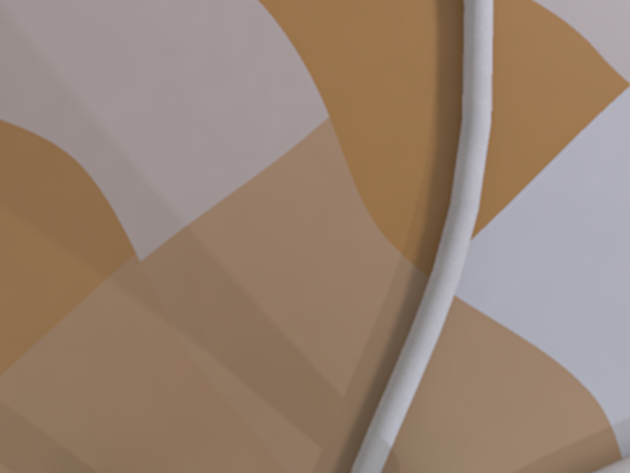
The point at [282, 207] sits 14 cm from the camera.
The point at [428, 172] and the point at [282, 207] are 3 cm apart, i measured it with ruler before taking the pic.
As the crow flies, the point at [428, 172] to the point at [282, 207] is 3 cm.
